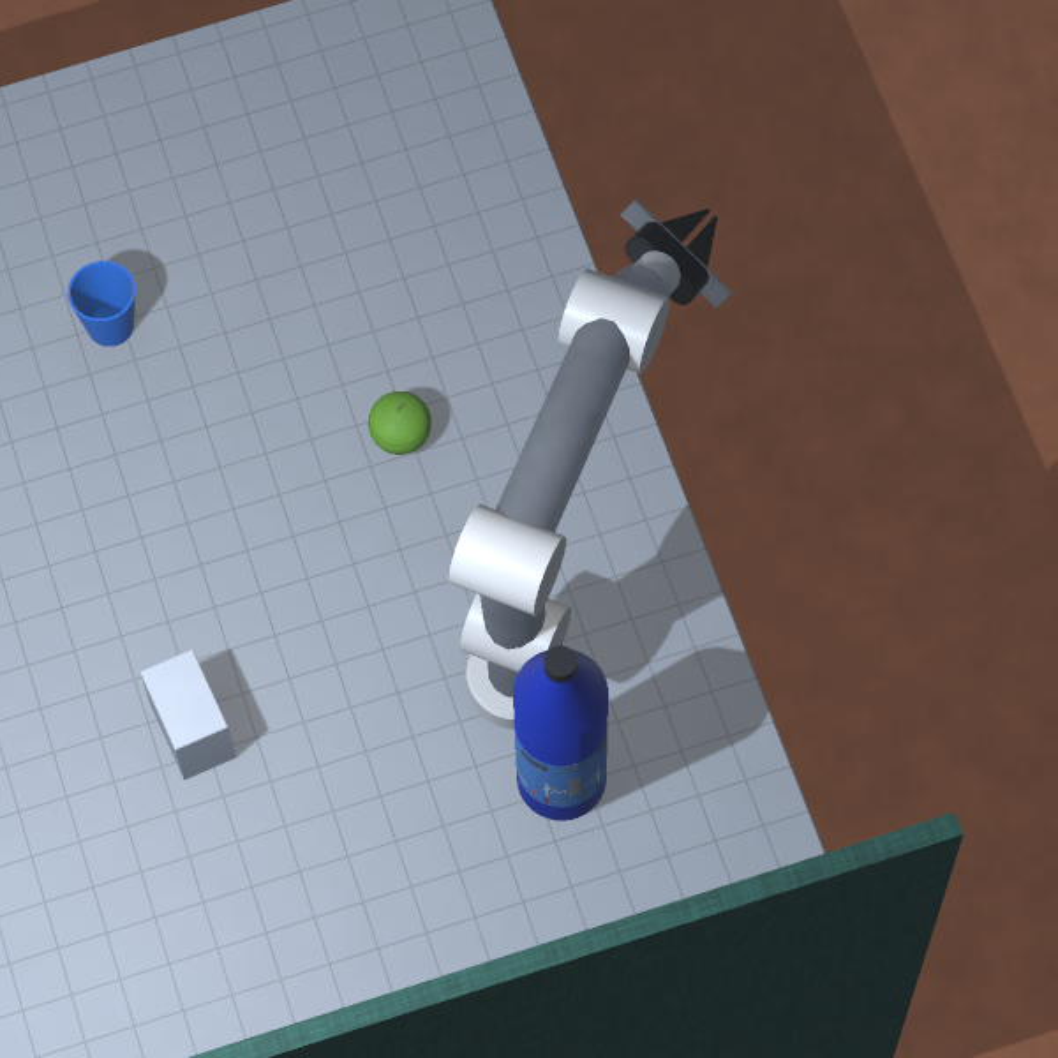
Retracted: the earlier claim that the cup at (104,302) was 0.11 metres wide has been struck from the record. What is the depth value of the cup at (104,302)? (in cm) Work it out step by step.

Physical size ≈ 6.9 cm
Edge pixels: (71, 304), (134, 304)
Size in the image = 134 - 71 = 63 px
Focal length ≈ 3460 px
Distance from the camera = focal length * physical size / size in the image = 3460 * 6.9 / 63 = 379.0 cm
